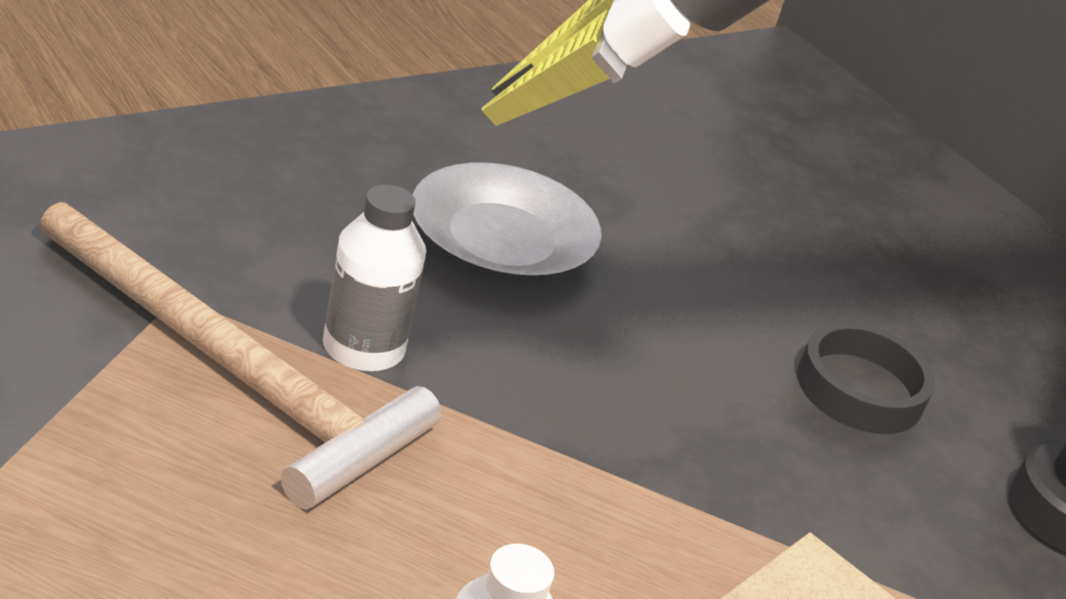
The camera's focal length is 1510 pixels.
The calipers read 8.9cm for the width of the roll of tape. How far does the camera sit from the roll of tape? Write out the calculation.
Actual size = 8.9 cm (as stated)
Endpoints: (803, 351), (926, 404)
Size in pixels = sqrt((926 - 803)^2 + (404 - 351)^2) = 134 px
Distance from the camera = focal length * actual size / size in pixels = 1510 * 8.9 / 134 = 100.3 cm
